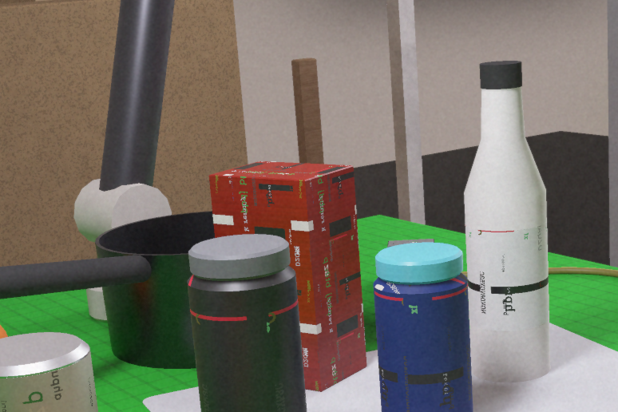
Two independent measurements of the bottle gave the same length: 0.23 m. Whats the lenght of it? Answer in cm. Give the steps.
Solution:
True size = 23.0 cm (as stated)
So the length is 23.0 cm.
